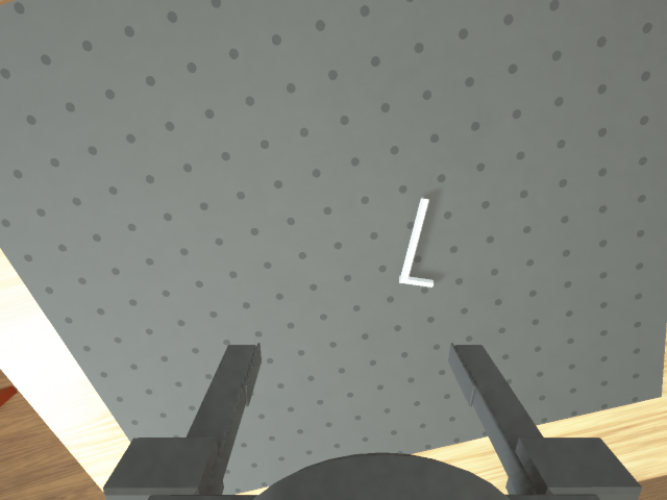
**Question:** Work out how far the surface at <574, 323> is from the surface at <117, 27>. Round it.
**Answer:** Roughly 0.38 meters

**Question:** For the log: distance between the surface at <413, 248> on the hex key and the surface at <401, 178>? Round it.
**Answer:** Roughly 0.05 meters

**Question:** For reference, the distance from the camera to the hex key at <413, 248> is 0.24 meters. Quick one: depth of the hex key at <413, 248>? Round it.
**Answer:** 0.24 meters

